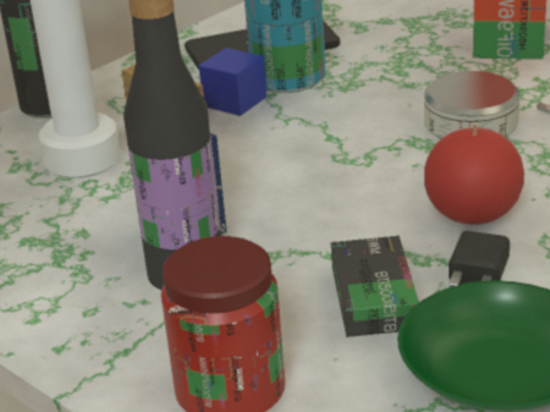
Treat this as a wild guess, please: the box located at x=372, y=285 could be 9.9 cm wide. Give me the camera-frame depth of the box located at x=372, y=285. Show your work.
True size ≈ 5.5 cm
Edges: (338, 292), (411, 277)
Apparent size = √((411 − 338)² + (292 − 277)²) = 75 px
Focal length ≈ 1260 px
Depth = focal length × true size / apparent size = 1260 × 5.5 / 75 = 92.4 cm
